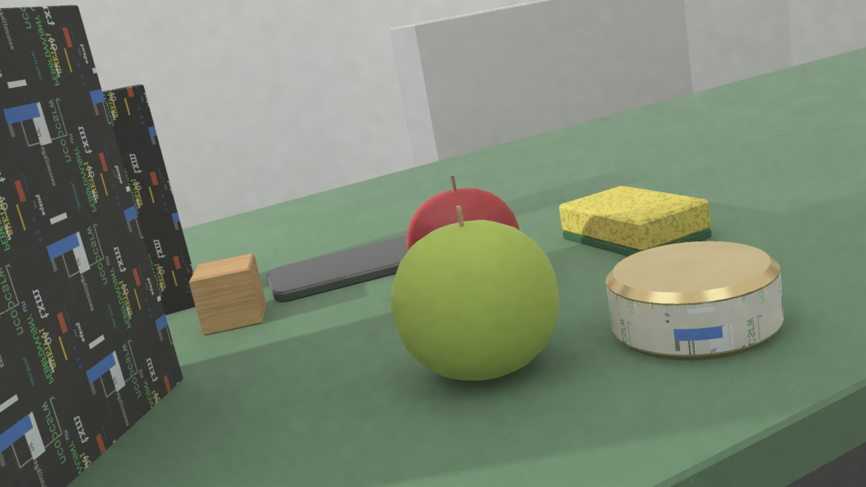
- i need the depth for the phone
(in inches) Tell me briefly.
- 24.5 in.
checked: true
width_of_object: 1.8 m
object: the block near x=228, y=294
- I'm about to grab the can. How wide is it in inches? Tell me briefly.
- It measures about 3.2 in.
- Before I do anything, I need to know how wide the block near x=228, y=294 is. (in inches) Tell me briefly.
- About 1.8 in, going by the photo. Is 1.8 m a typo?
